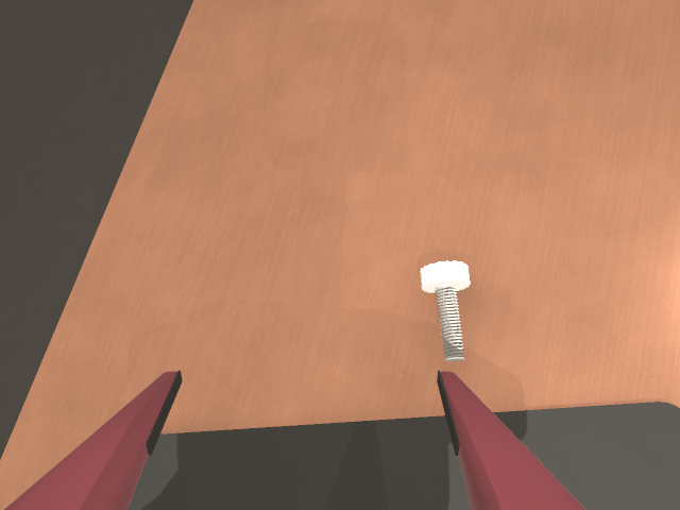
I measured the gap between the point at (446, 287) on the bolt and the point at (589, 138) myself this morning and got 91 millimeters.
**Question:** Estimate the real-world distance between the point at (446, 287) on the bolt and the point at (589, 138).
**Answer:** 91 millimeters

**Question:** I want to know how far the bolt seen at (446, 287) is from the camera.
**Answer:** 198 millimeters

